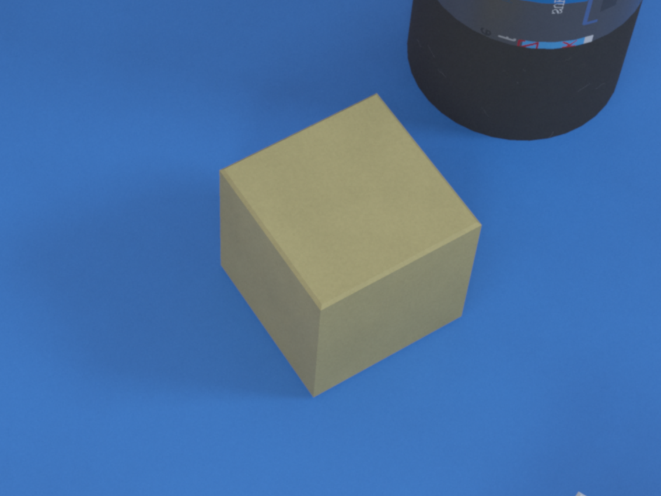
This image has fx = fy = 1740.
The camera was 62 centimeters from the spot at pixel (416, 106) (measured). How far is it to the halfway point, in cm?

That would be 31 centimeters.

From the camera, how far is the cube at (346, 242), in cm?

Depth: 52 centimeters.

